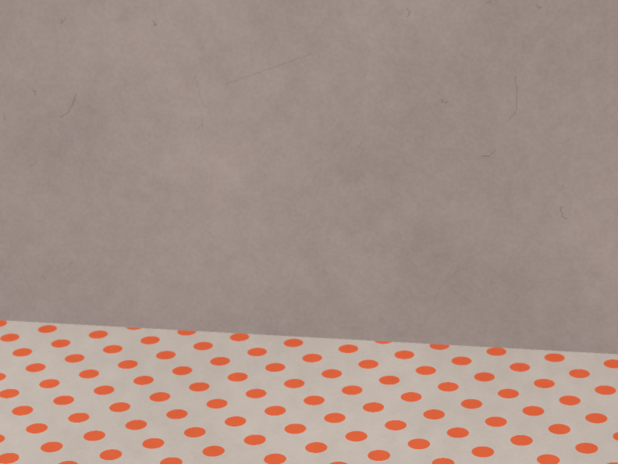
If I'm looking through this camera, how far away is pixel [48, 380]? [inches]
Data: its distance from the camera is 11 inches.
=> 11
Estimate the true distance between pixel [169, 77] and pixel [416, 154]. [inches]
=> 1.7
